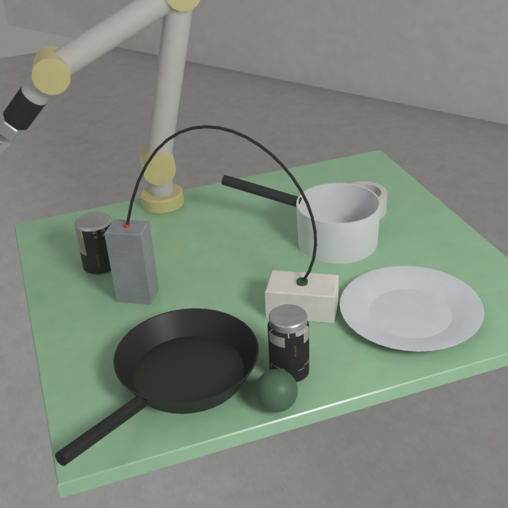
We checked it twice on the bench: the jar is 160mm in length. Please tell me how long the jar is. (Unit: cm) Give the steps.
Real size = 16.0 cm (from the question)
No estimate is needed, so the answer is 16.0 cm.
